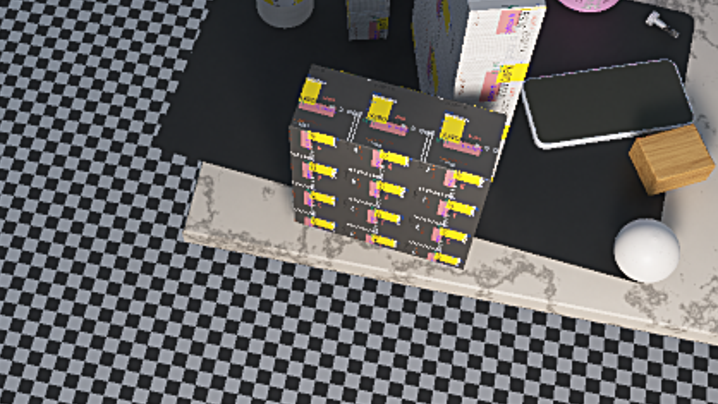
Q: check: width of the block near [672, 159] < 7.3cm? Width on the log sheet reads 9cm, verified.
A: no
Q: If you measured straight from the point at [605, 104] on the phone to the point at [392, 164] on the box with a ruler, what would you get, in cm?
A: roughly 43.1cm
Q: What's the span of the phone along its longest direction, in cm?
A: roughly 21.3cm
